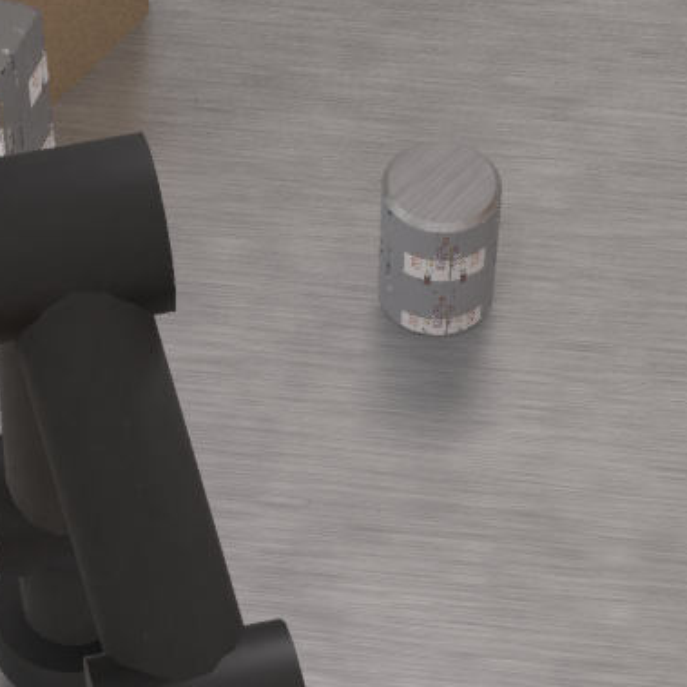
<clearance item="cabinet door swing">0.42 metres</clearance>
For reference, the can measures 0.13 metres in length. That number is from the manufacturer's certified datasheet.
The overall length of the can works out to 0.13 metres.
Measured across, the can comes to 0.08 metres.
